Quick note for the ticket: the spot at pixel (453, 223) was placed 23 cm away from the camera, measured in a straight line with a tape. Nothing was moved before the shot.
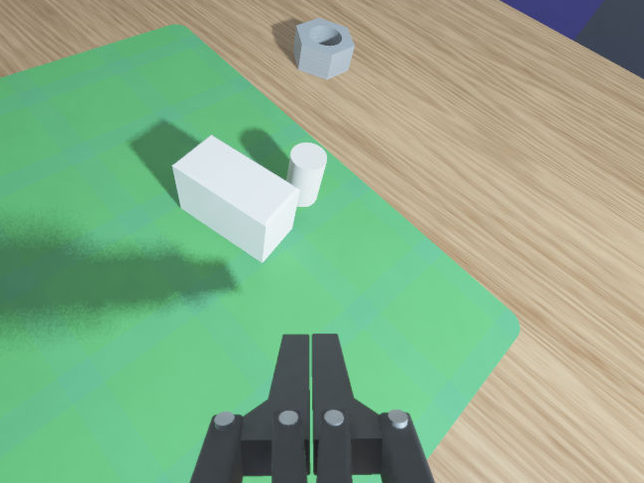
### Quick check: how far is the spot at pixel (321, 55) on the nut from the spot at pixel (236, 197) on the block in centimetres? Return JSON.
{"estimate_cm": 14.9}

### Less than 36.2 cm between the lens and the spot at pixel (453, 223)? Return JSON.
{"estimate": true}

